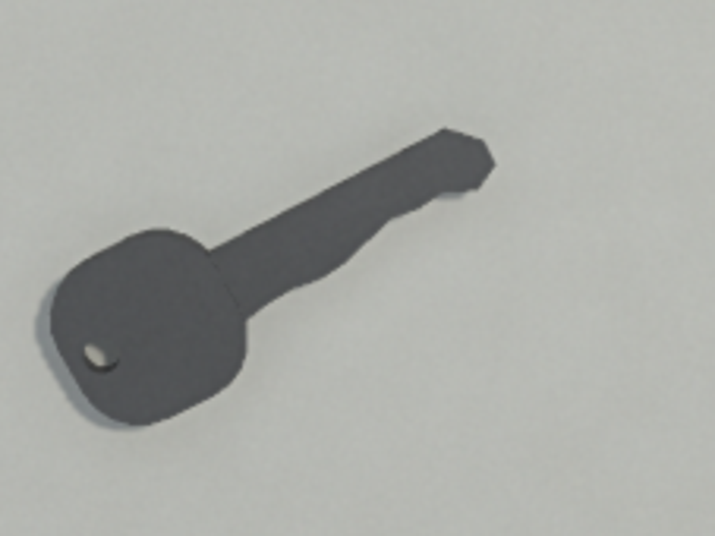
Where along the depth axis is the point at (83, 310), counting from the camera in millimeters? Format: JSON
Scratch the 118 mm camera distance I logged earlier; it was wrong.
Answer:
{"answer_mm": 181}
